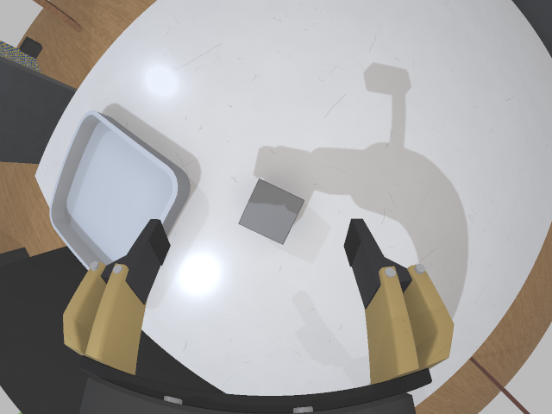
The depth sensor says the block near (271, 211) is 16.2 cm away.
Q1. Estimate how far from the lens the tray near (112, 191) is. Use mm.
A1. approx. 198mm

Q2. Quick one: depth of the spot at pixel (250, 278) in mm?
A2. approx. 205mm

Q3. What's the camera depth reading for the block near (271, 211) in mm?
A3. 162mm

